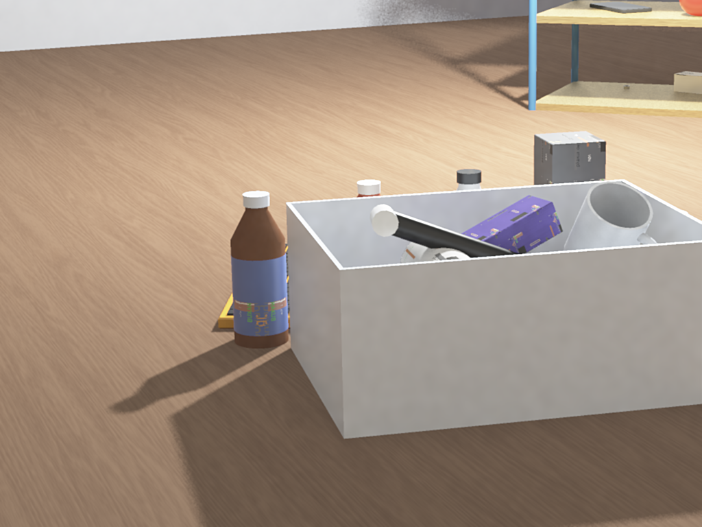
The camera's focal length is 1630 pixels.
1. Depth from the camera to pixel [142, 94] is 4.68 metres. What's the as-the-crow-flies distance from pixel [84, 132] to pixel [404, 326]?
I get 2.28 metres.
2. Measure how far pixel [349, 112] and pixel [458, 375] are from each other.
It comes to 2.35 metres.
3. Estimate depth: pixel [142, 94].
It's 4.68 metres away.
